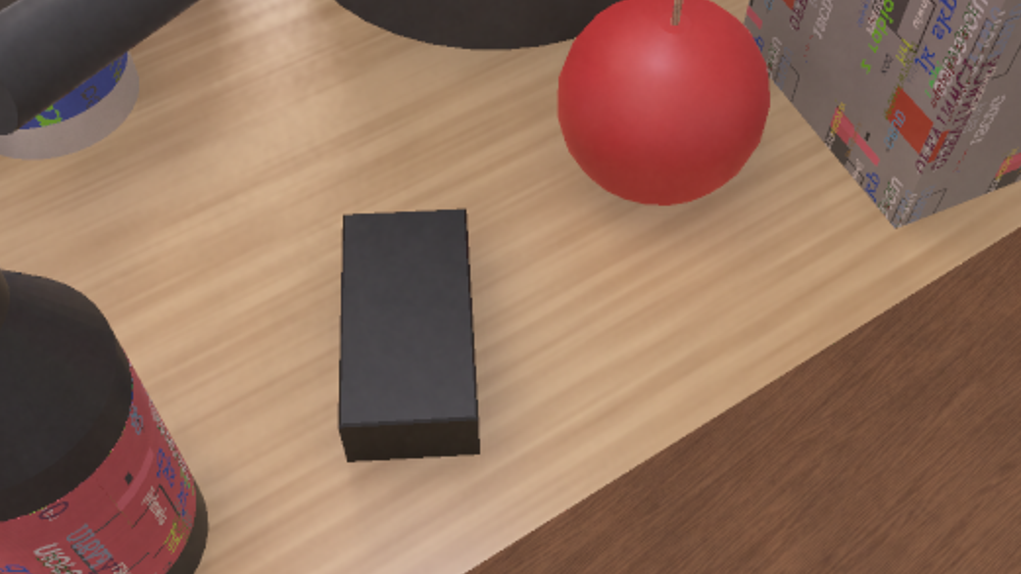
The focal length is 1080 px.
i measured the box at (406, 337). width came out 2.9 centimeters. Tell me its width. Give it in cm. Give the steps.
Actual size ≈ 2.9 cm (as stated)
Answer: 2.9 cm
